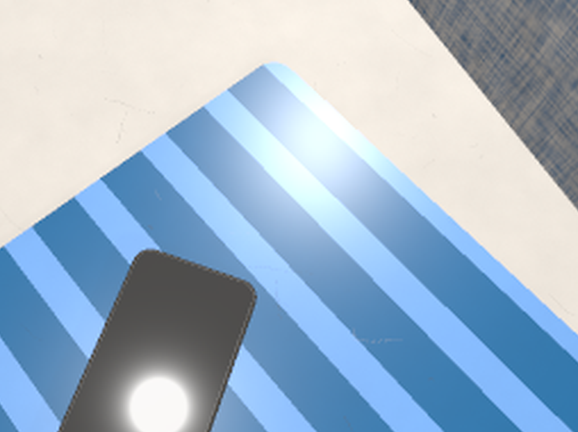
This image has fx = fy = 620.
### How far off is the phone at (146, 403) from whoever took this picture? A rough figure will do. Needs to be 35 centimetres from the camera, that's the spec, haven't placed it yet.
approximately 29 centimetres

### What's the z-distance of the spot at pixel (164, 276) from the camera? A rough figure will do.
approximately 32 centimetres

